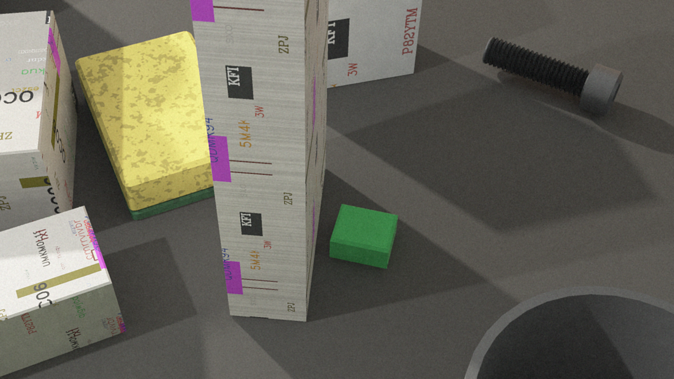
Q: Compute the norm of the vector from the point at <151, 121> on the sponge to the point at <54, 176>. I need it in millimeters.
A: 56 mm
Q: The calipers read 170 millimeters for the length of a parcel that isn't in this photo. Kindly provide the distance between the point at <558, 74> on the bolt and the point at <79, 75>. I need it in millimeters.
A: 249 mm
